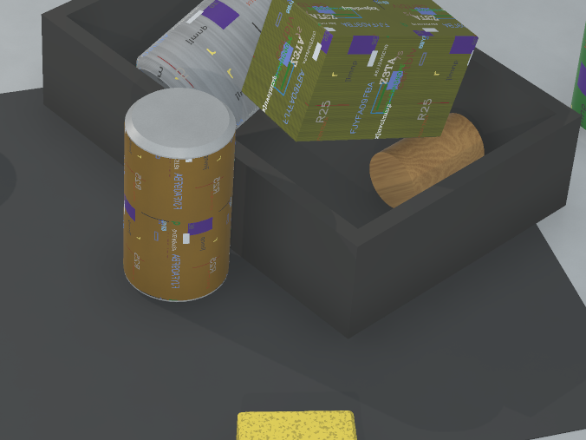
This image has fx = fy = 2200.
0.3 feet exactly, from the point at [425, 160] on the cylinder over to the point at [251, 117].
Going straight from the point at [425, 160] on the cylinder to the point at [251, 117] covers 0.3 feet.
